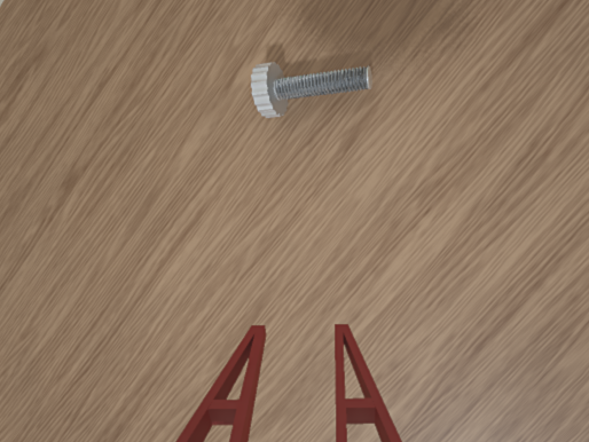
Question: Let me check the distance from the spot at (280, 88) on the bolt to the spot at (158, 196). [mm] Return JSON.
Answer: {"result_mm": 145}

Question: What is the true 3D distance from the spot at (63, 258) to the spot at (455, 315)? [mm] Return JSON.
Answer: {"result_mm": 349}

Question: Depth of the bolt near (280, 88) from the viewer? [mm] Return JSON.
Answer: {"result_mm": 282}

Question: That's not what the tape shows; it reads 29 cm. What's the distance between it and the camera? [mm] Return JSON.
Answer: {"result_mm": 290}

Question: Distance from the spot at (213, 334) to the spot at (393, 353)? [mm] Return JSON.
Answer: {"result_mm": 147}

